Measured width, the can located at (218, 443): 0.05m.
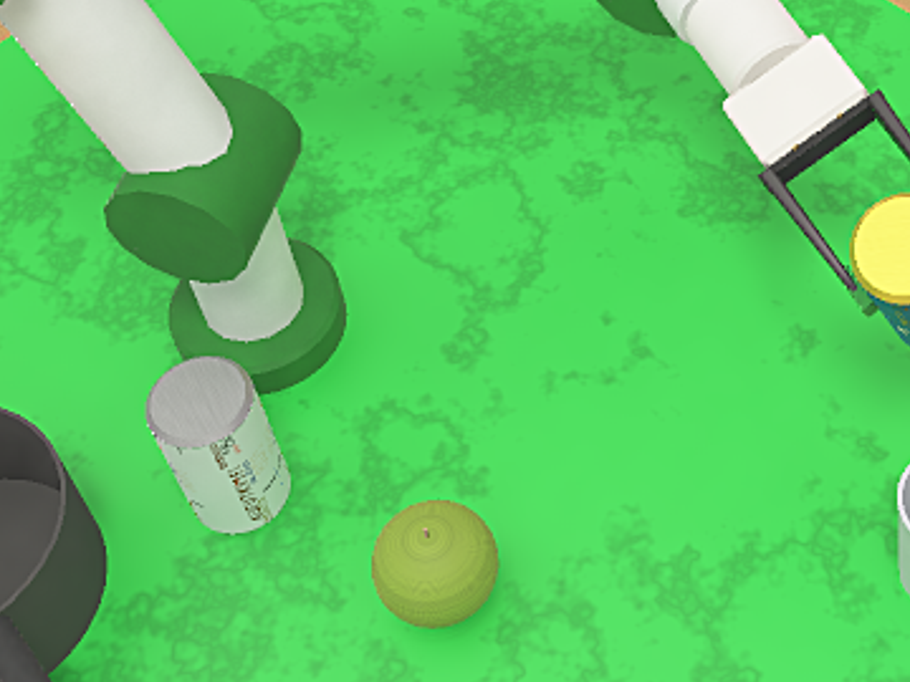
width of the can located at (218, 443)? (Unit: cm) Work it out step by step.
Physical size = 5.0 cm (from the question)
Answer: 5.0 cm
